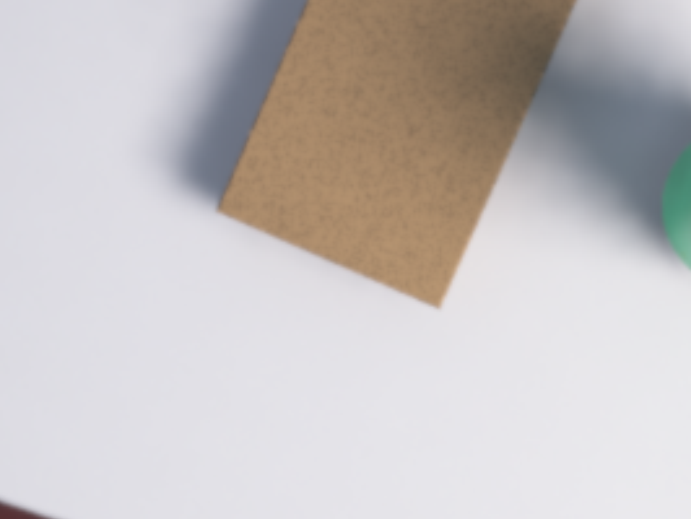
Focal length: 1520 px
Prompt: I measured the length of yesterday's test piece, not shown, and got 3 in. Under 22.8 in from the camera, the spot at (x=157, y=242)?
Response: Yes

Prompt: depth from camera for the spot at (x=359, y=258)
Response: 18.3 in

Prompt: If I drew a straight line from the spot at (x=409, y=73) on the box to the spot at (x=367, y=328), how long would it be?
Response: 3.3 in

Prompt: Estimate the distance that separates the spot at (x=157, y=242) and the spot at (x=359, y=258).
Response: 2.8 in

